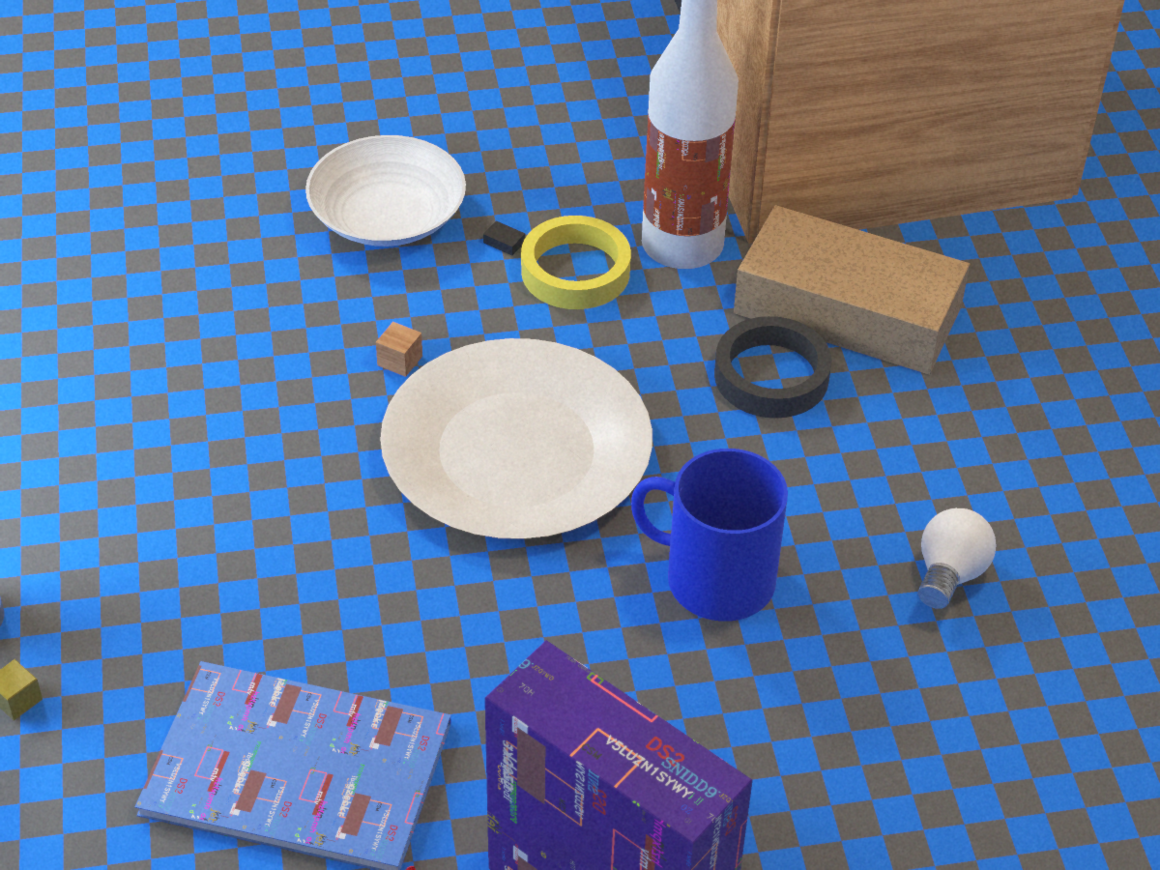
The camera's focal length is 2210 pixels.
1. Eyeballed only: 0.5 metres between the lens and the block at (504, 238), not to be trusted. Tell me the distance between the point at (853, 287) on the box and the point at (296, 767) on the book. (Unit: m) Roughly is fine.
around 0.7 metres
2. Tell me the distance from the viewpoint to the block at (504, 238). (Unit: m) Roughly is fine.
around 2 metres
